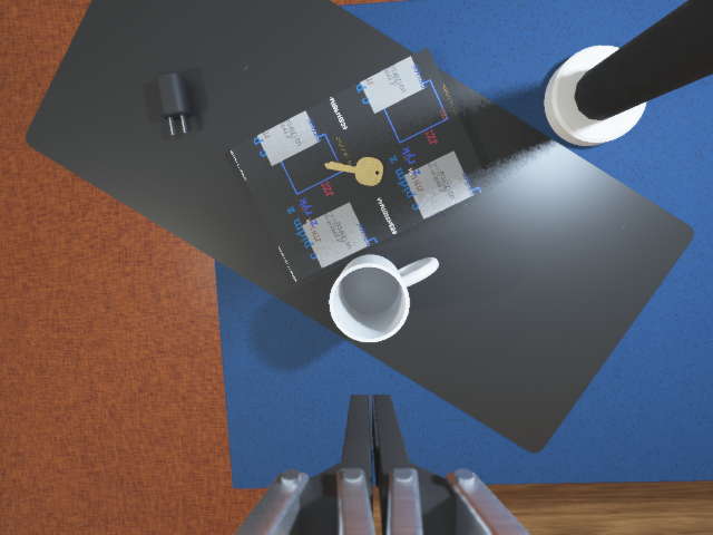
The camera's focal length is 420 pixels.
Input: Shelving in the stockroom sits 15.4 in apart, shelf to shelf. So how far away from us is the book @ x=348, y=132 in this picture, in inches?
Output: Looks like 16.6 in.
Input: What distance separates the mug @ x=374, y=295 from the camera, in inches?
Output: Close to 17.5 in.
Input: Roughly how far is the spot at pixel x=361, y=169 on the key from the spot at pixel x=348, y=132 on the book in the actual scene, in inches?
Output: That's roughly 1.6 in.
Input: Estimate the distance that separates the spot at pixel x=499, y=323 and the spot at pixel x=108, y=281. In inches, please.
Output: Straight line: 47.8 in.
